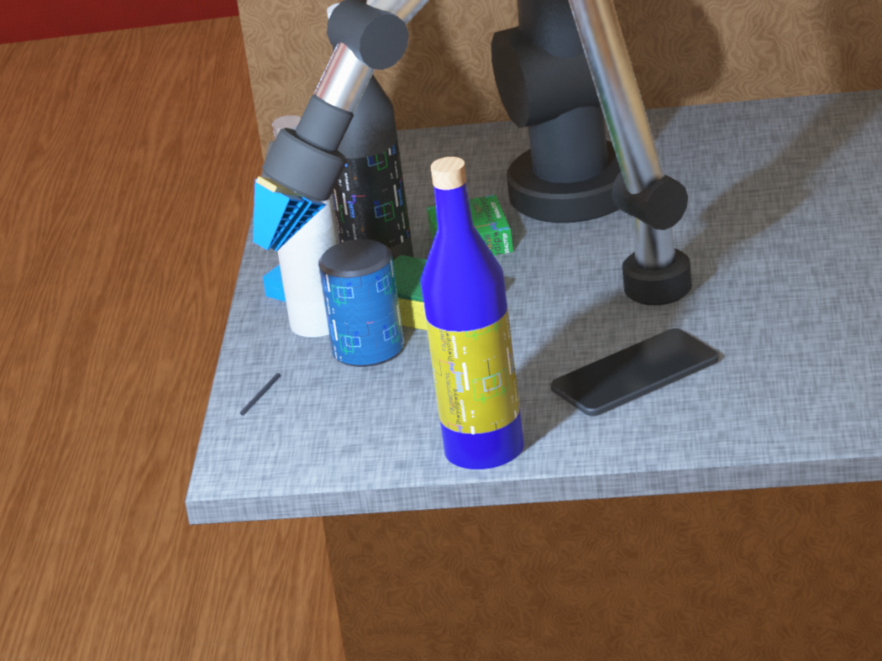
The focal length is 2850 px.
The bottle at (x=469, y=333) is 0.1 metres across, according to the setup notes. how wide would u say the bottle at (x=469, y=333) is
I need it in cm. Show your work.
Actual span ~ 10.0 cm (given)
So the width is 10.0 cm.
